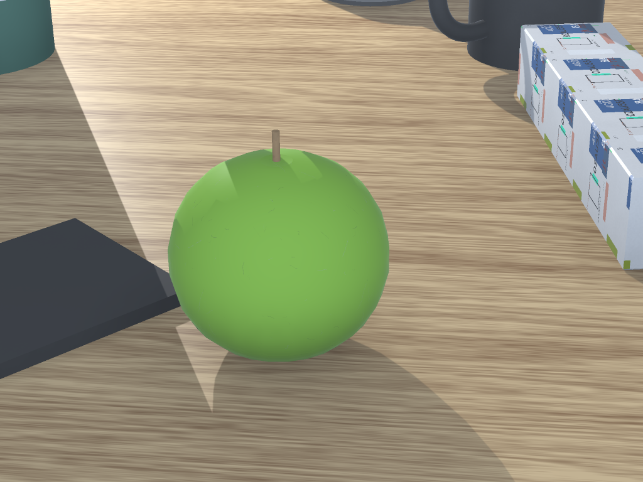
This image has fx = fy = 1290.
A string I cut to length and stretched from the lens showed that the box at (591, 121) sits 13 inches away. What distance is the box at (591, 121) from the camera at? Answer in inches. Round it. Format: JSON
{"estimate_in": 13}
